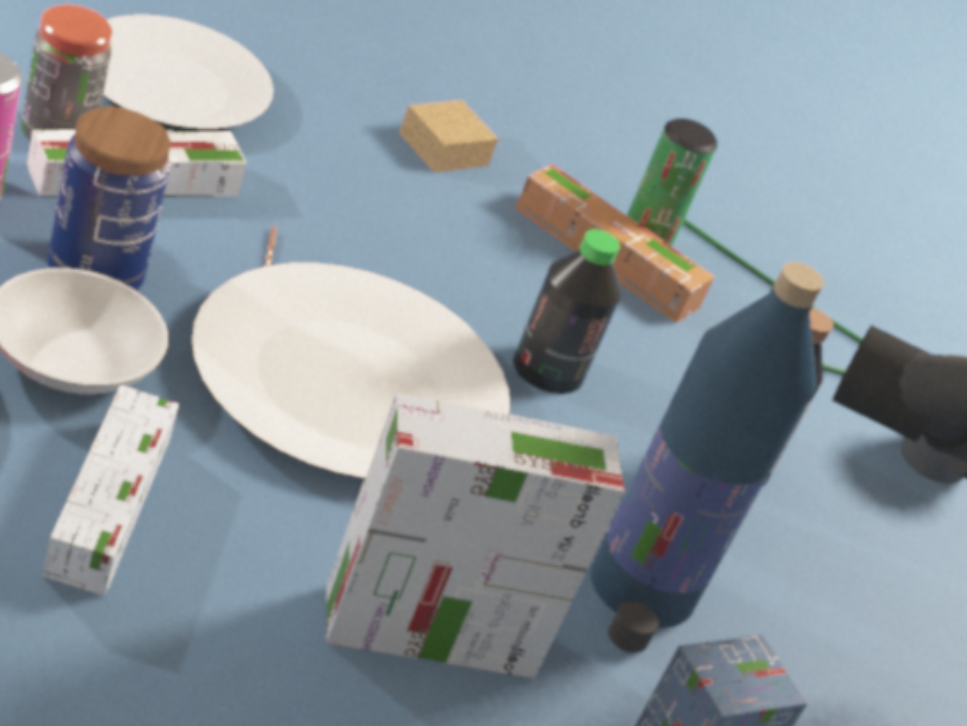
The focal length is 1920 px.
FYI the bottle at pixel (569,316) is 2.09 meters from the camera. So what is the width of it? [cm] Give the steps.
Depth ~ 209.0 cm (from the question)
Endpoints: (537, 296), (609, 325)
Apparent span = sqrt((609 - 537)**2 + (325 - 296)**2) = 78 px
Real span = depth * apparent span / focal length = 209.0 * 78 / 1920 = 8.5 cm
